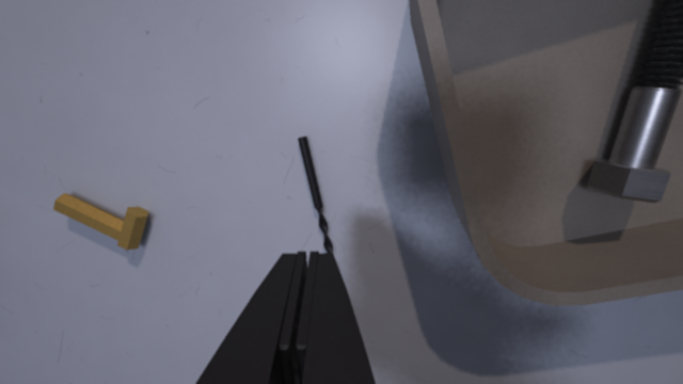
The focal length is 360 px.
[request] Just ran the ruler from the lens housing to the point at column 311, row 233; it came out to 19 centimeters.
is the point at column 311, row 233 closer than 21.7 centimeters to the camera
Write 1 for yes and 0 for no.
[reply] 1
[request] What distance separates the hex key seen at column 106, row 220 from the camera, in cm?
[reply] 19.6 centimeters
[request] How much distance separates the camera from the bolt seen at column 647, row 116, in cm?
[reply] 13.4 centimeters
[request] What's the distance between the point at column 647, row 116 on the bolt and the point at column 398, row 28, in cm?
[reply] 10.2 centimeters
